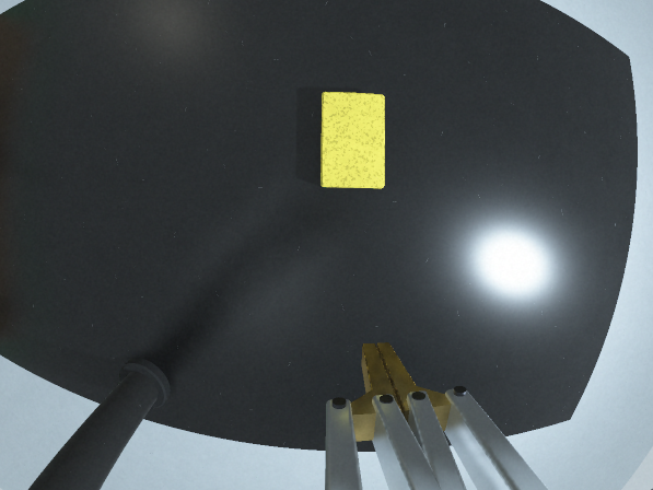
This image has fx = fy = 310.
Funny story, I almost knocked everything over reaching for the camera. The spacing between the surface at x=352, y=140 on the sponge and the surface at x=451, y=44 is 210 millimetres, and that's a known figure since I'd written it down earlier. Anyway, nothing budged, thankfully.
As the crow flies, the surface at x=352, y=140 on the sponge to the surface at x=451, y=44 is 210 millimetres.
